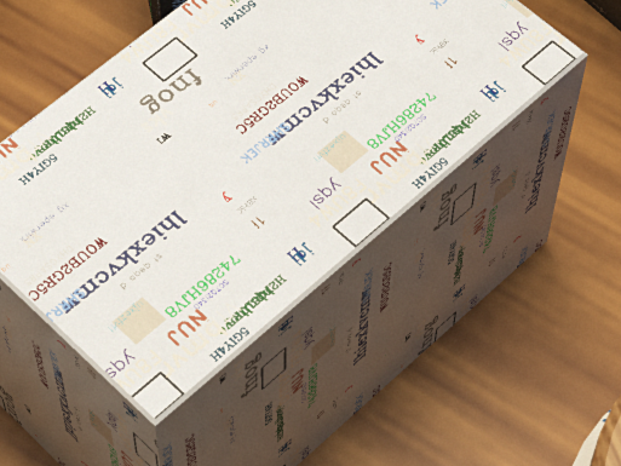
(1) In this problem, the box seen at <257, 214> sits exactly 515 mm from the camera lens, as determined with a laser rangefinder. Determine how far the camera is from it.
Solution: 515 mm
